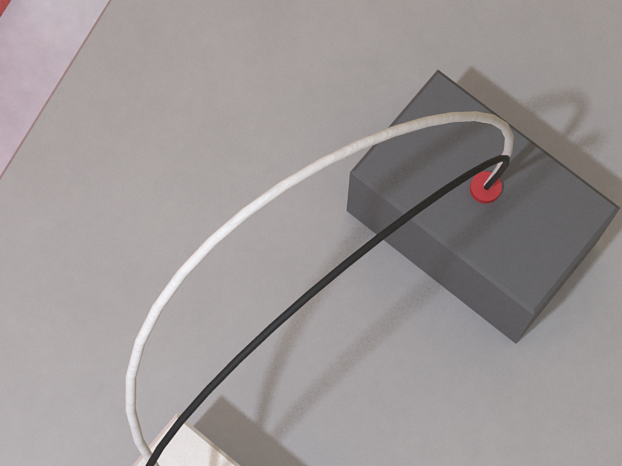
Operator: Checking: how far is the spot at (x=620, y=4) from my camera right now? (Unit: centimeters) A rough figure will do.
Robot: 96
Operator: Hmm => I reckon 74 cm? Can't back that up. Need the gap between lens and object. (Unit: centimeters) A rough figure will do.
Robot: 96
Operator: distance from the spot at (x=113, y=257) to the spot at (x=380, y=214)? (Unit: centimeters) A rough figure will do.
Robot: 16
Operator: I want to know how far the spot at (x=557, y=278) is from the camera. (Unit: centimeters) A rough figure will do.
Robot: 83
